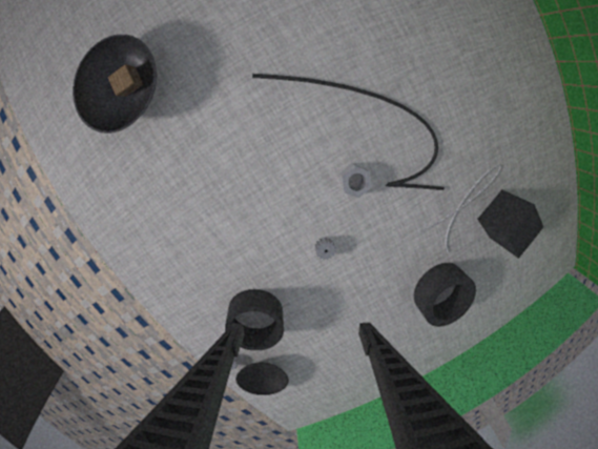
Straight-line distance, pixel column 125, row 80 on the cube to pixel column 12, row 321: 270 cm.
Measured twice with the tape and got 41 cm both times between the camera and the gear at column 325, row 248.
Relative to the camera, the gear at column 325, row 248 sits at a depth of 41 cm.
